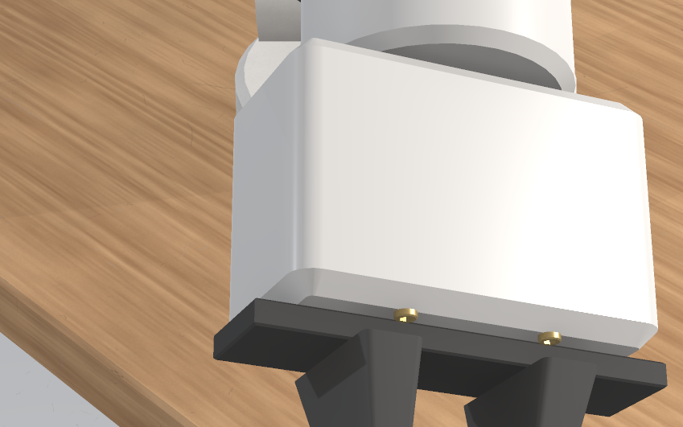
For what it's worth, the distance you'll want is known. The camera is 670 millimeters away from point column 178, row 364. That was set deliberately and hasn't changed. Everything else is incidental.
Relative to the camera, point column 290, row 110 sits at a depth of 389 millimeters.
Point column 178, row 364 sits 670 millimeters from the camera.
